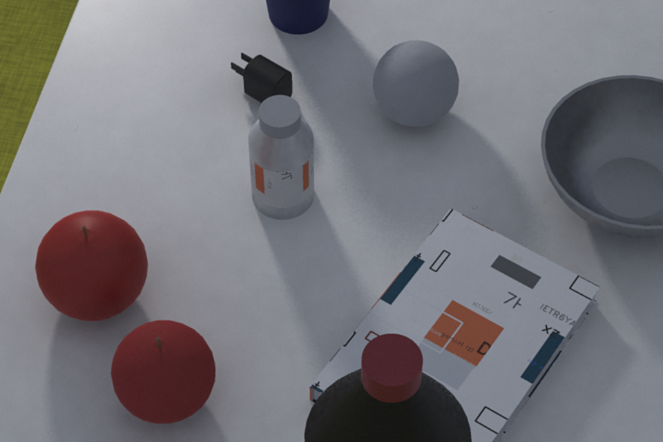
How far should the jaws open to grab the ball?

6.5 cm

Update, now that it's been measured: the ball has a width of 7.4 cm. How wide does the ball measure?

7.4 cm

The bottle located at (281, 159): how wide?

5.2 cm

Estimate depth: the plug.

144.7 cm

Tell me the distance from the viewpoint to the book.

131.5 cm

